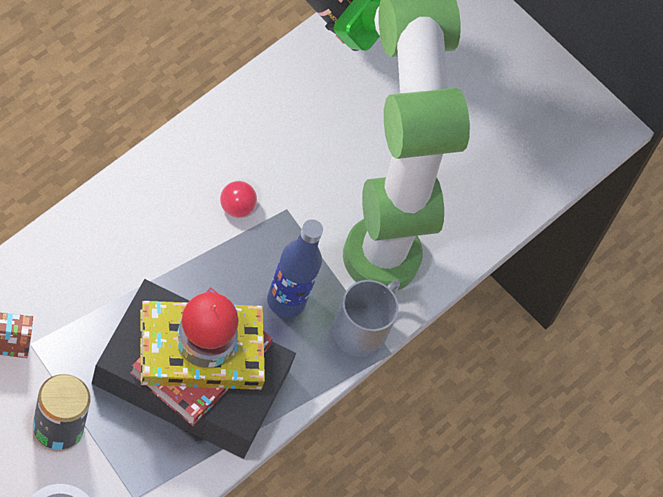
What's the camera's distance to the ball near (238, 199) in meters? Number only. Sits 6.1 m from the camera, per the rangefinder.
6.1
